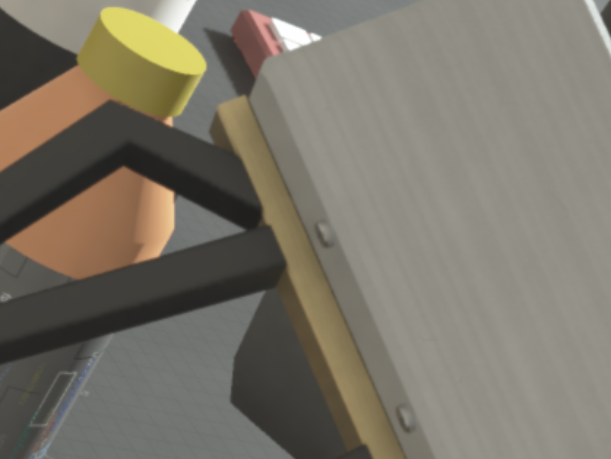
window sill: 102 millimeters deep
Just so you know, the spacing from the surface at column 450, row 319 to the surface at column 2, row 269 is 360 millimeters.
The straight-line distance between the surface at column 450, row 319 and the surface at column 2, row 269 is 360 millimeters.
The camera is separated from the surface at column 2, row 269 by 986 millimeters.
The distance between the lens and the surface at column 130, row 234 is 988 millimeters.
